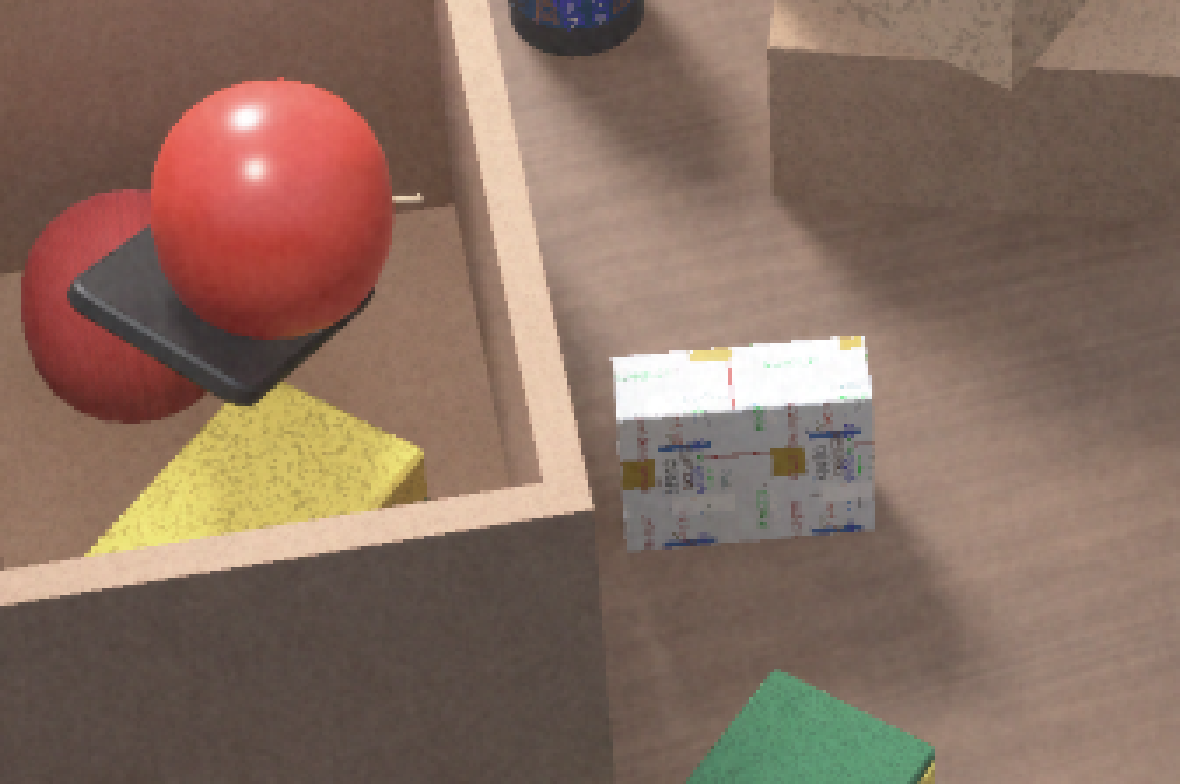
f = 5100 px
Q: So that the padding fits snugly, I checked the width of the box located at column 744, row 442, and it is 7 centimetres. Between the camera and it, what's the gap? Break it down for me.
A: Real size = 7.0 cm, as given
Edges: (622, 454), (869, 432)
Size in pixels = √((869 - 622)² + (454 - 432)²) = 248 px
Depth = focal length · real size / size in pixels = 5100 · 7.0 / 248 = 144.0 cm
